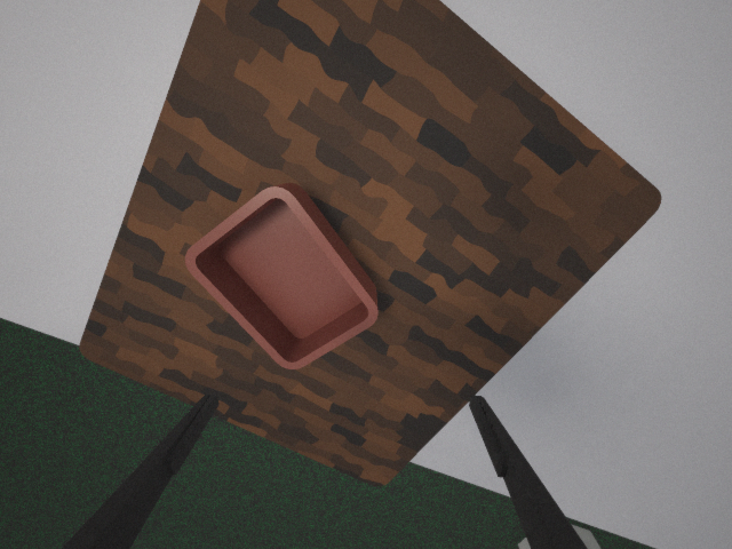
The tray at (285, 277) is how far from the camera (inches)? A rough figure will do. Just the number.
10
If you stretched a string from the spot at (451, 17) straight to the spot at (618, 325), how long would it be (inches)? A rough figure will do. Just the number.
12
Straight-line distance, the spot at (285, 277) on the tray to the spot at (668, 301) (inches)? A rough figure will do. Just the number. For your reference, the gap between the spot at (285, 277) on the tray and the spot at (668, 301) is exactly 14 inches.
14
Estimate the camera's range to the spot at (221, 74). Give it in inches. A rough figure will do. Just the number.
8
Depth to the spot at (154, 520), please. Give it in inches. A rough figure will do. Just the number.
65
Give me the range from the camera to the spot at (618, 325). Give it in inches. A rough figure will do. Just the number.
11
